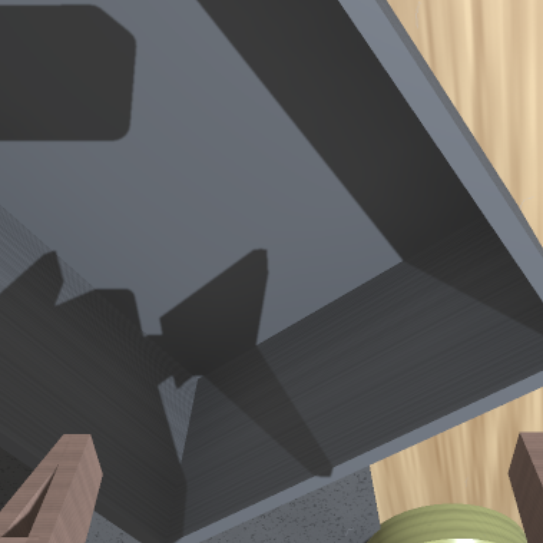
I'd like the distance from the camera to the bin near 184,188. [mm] 220 millimetres.
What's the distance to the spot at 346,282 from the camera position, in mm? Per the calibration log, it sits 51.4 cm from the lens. 514 millimetres.
